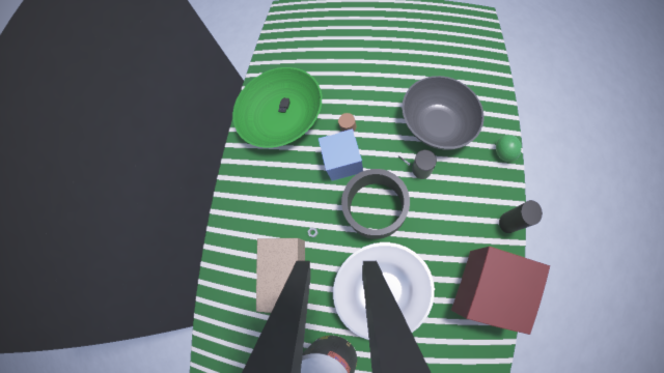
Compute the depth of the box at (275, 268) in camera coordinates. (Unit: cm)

That's 39.5 centimetres.

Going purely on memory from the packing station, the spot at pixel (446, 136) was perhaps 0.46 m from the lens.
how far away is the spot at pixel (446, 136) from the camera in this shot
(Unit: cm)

I'd say 44.7 centimetres.

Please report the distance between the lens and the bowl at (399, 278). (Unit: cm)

40.1 centimetres, roughly.

